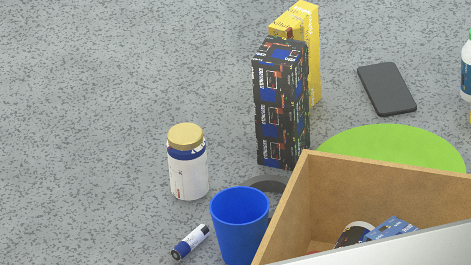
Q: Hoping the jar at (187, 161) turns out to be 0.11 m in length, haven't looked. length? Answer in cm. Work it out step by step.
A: Depth ≈ 251.8 cm
Edge pixels: (183, 123), (191, 200)
Apparent span = √((191 − 183)² + (200 − 123)²) = 77 px
Focal length ≈ 1620 px
Physical span = depth × apparent span / focal length = 251.8 × 77 / 1620 = 12.0 cm
